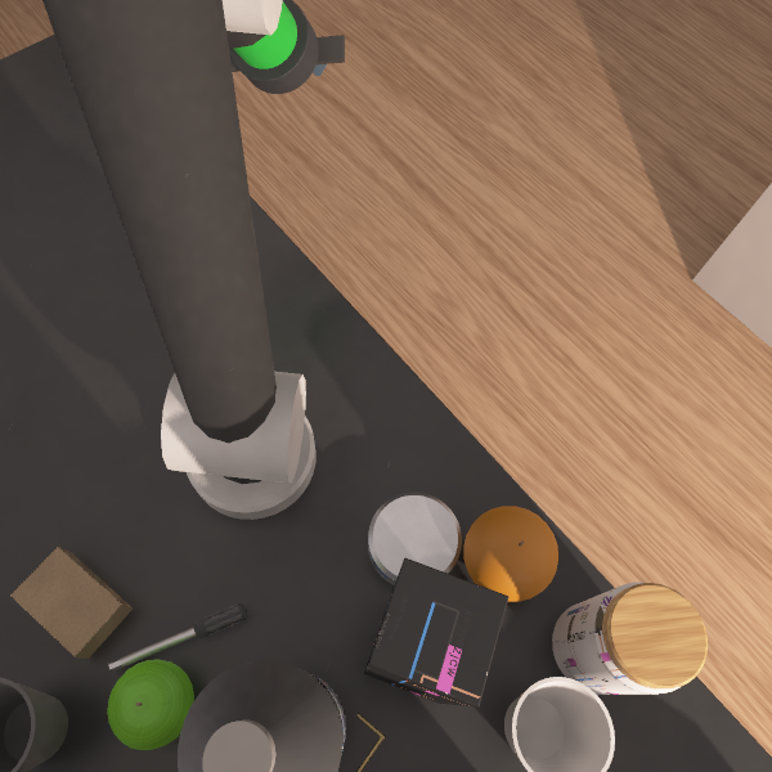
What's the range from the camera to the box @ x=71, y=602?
0.585 m
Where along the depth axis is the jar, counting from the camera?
0.479 m
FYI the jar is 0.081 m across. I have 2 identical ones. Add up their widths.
0.162 m
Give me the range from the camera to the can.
0.66 m
